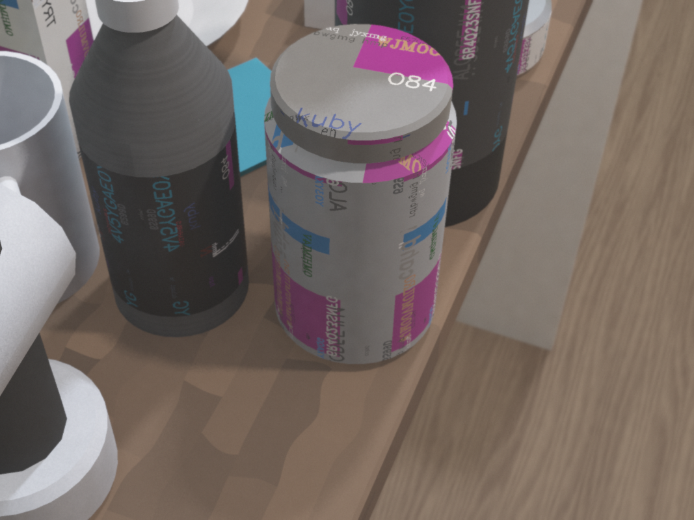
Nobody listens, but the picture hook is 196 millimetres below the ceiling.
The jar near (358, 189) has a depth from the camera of 390 millimetres.
